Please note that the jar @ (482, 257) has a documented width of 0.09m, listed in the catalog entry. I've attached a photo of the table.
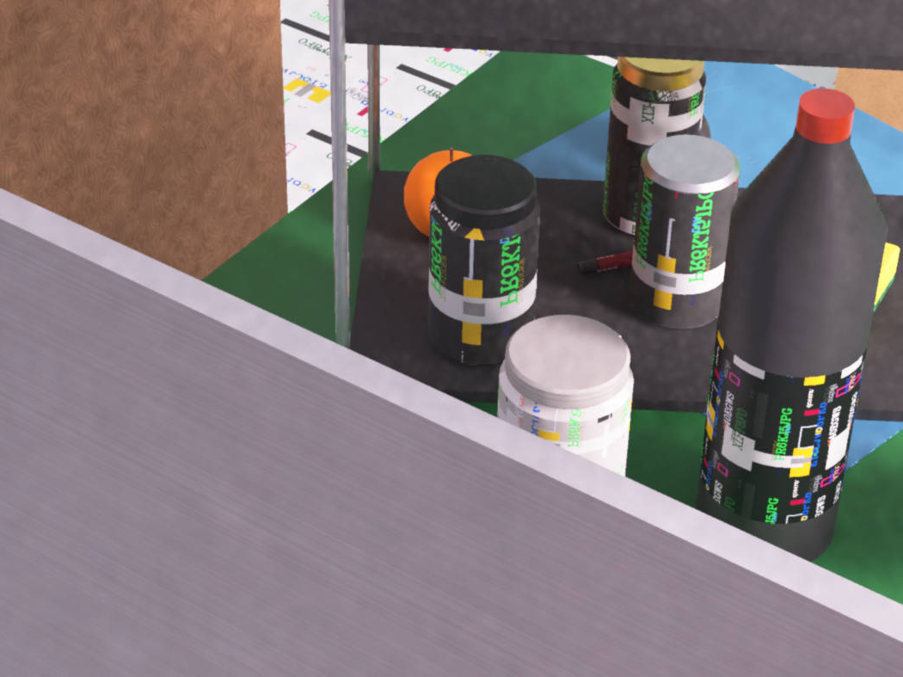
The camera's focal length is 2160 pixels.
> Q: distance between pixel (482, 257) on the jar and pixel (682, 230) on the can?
0.18m.
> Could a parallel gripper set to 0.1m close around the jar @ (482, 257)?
Yes.
